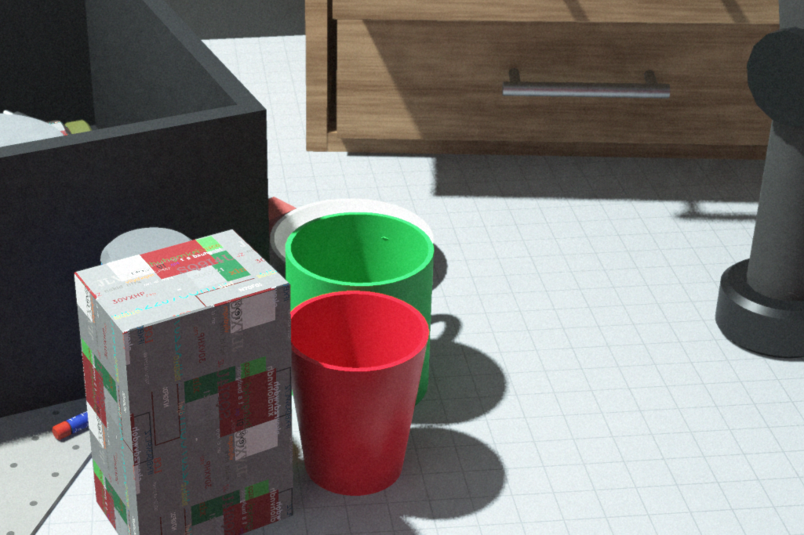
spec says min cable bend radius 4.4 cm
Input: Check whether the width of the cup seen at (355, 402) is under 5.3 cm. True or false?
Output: false
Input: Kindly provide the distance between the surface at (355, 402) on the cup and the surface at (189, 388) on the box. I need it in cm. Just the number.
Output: 9.7
